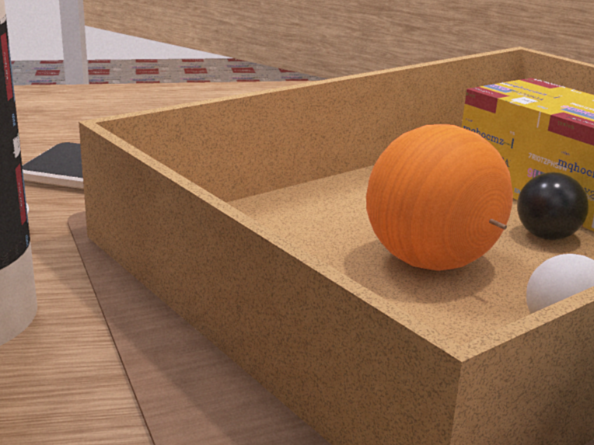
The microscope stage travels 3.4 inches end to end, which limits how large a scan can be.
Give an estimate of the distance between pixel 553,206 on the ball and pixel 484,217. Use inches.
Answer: 3.1 inches
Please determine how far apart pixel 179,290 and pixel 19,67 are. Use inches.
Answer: Straight line: 175.3 inches.
